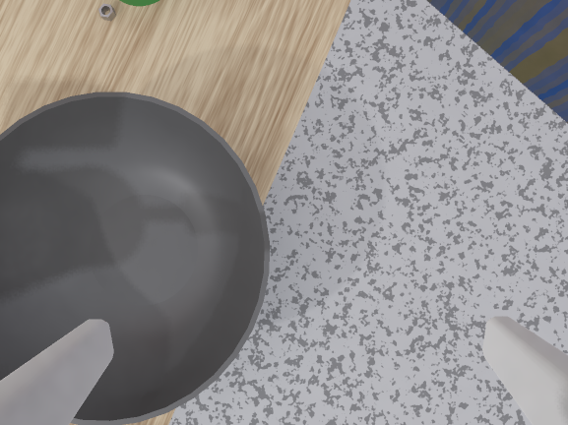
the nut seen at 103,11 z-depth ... 259 millimetres
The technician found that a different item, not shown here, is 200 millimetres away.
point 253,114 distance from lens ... 253 millimetres
